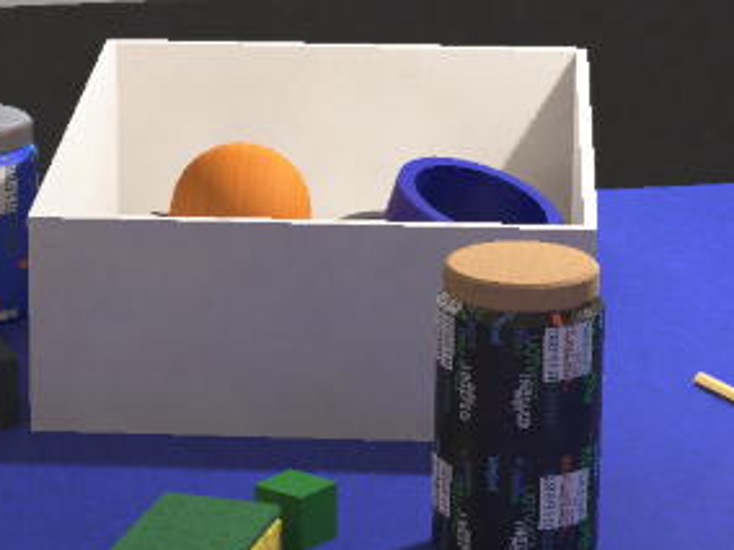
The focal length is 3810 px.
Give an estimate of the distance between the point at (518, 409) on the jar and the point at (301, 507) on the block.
0.13m
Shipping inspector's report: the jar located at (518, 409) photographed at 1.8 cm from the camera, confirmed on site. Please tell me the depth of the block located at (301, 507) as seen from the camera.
1.87m
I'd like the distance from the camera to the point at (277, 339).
2.02m
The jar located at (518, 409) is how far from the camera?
It looks closer to 1.82m, so I'd double-check that 1.8 cm.
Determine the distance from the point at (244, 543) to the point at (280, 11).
4.93m
